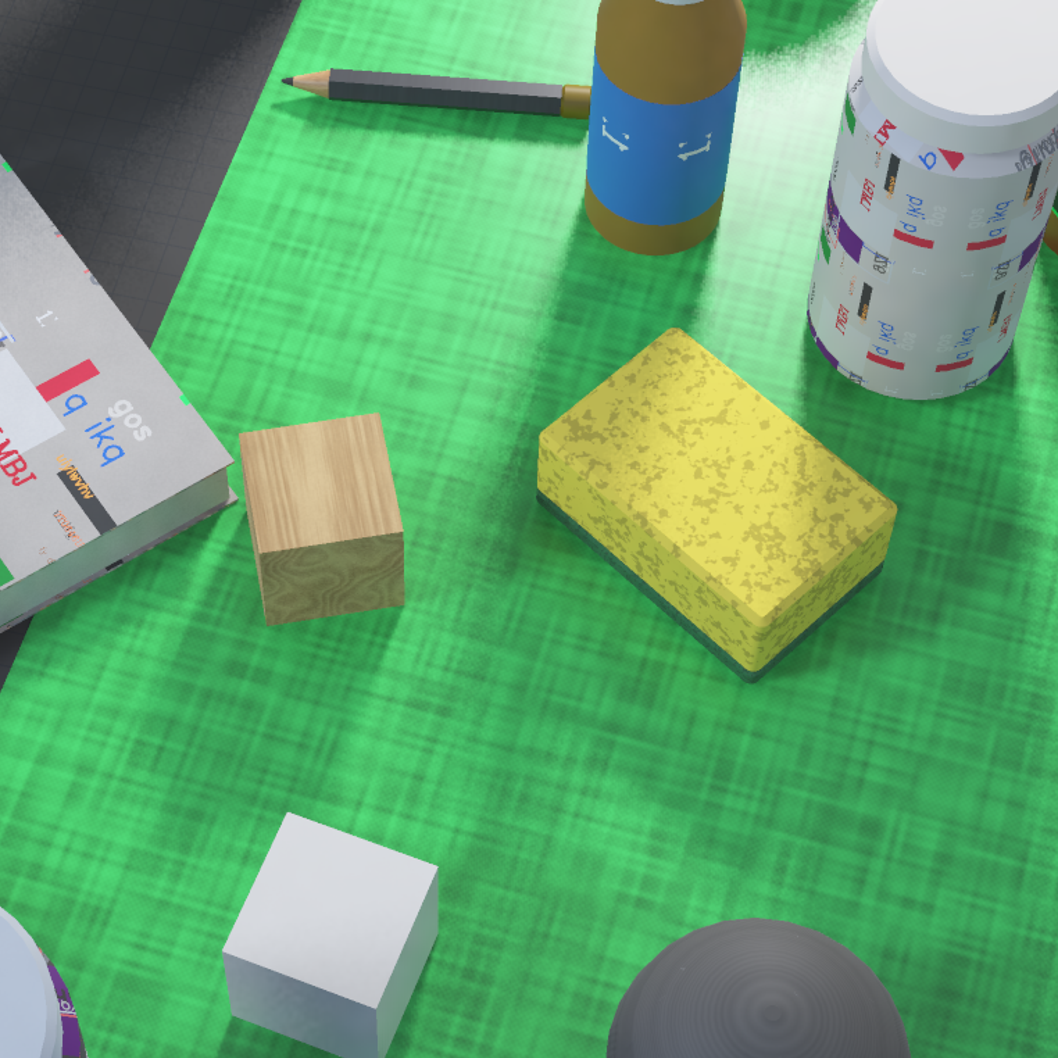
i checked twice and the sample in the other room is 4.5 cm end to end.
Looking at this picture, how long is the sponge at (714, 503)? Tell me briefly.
9.1 cm.

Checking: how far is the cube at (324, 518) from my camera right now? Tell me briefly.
About 78.8 cm.

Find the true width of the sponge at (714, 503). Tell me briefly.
Close to 6.3 cm.

